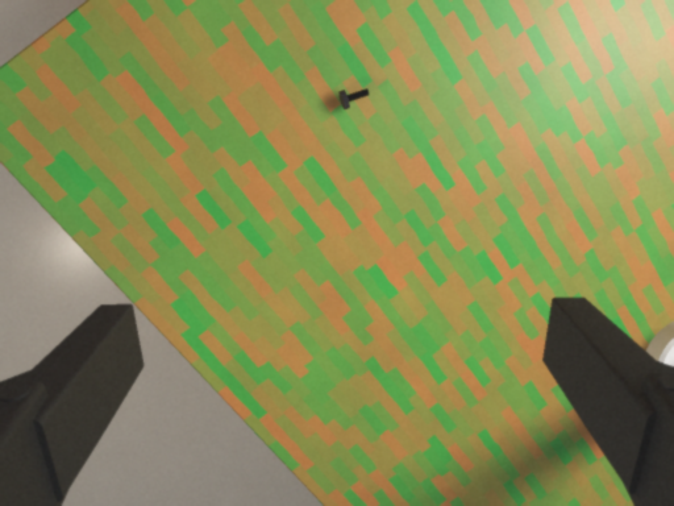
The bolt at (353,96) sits 0.391 m from the camera.
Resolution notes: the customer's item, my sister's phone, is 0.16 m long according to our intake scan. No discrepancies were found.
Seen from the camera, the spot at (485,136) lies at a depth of 0.425 m.
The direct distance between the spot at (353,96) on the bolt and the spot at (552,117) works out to 0.172 m.
